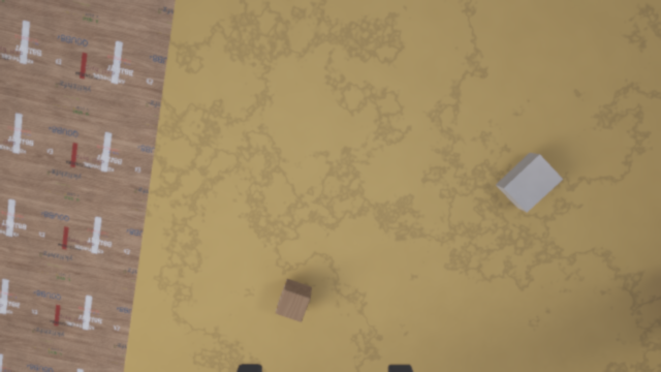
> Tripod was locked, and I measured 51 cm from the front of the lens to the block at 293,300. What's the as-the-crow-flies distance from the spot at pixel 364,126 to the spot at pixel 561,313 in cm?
Approx. 37.1 centimeters.
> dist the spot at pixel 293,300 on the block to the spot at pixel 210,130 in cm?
Approx. 23.7 centimeters.
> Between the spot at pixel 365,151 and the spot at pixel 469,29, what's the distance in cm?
Approx. 19.2 centimeters.
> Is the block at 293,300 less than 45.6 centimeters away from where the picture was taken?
No.
